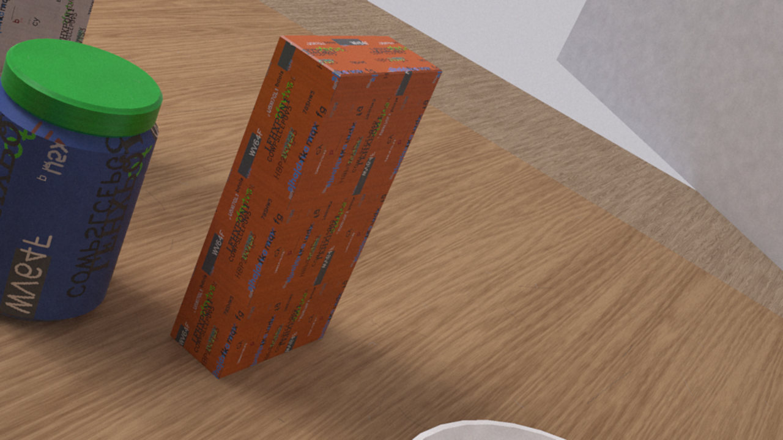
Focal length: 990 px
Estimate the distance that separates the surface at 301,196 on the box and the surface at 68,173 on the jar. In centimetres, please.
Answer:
10.4 cm
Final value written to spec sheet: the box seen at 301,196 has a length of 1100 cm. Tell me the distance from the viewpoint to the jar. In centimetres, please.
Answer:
43.8 cm
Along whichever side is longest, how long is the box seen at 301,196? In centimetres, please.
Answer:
1100 cm can't be right. It looks like about 18.6 cm.
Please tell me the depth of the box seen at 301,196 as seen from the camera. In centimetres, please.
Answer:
45.9 cm
